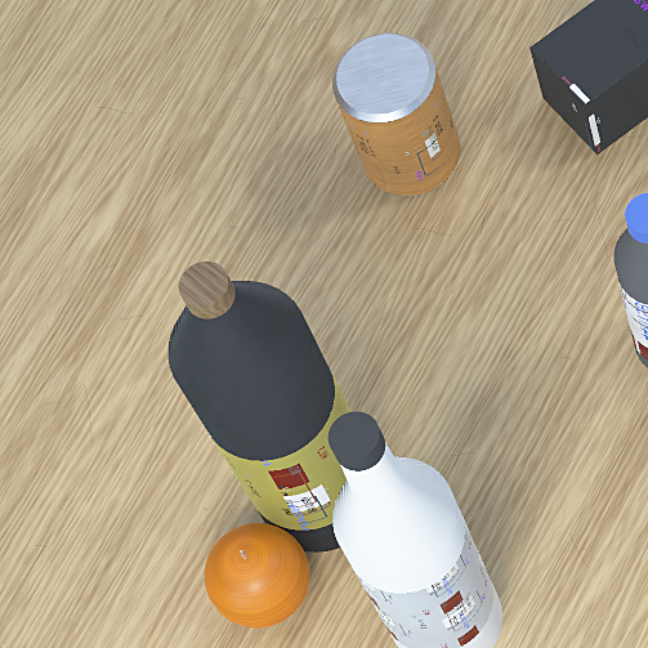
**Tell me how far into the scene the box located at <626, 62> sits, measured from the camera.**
177 cm

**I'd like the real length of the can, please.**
12 cm

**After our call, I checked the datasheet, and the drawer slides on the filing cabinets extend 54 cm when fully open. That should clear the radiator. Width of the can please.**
7 cm

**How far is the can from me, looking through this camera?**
174 cm

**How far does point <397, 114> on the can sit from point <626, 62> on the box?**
17 cm

